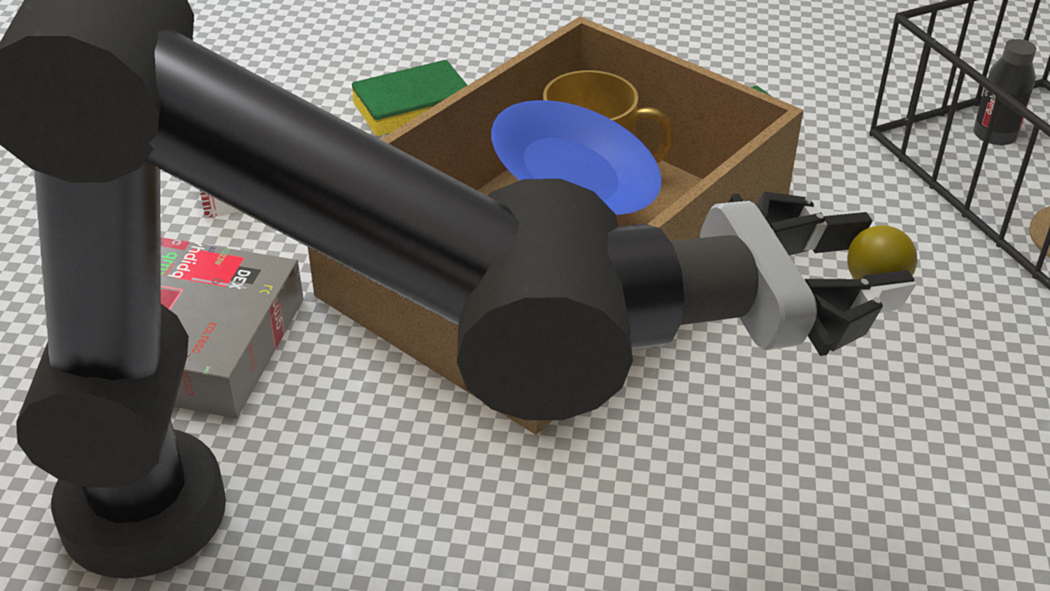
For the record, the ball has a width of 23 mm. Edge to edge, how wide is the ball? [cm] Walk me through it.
True size ≈ 2.3 cm, as given
No estimate is needed, so the answer is 2.3 cm.
